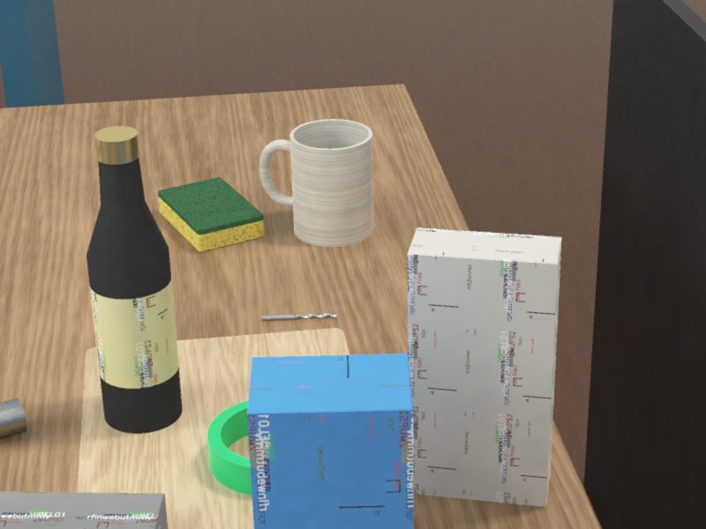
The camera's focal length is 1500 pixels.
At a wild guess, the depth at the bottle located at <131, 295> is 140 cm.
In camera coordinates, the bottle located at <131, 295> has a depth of 108 cm.
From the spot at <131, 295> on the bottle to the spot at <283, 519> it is 26 cm.
